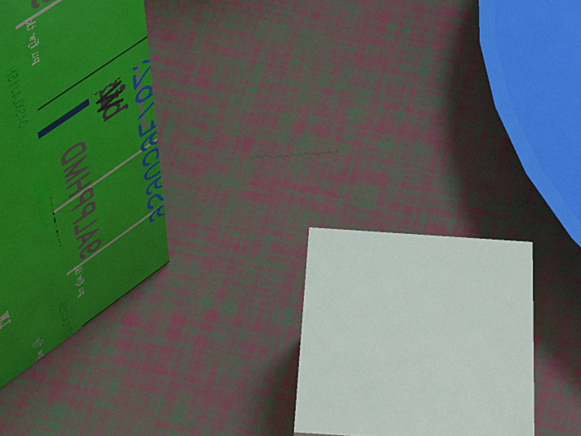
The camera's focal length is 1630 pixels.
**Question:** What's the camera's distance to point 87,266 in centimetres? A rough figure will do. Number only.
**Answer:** 28

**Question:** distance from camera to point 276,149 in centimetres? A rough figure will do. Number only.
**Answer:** 32

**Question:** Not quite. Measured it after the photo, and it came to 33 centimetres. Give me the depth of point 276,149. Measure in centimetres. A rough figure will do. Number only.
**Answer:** 33

